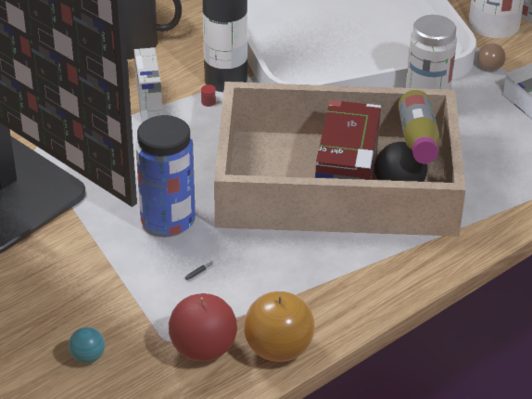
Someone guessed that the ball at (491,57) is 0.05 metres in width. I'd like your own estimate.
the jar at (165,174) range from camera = 1.59 metres.
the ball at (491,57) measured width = 0.04 metres.
